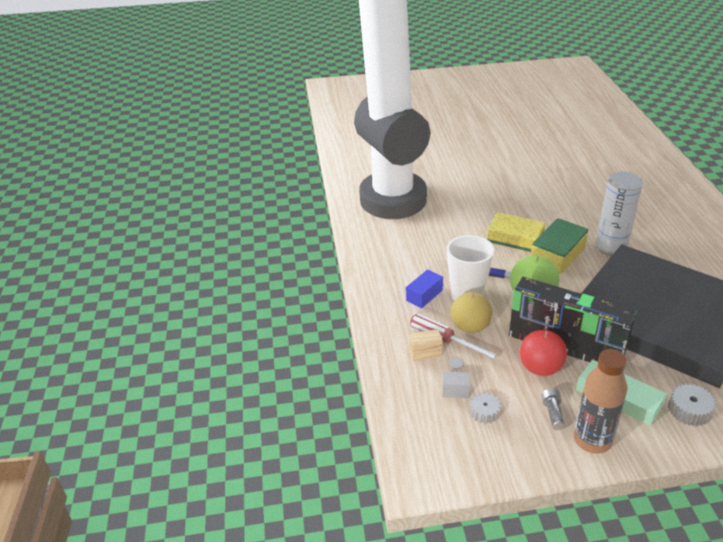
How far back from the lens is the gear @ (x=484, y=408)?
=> 36.4 inches
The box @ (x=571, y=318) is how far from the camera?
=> 38.3 inches
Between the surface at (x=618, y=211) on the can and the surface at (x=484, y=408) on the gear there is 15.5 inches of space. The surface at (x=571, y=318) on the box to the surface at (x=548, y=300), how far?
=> 1.5 inches
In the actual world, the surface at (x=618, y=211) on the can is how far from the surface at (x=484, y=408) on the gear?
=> 15.5 inches
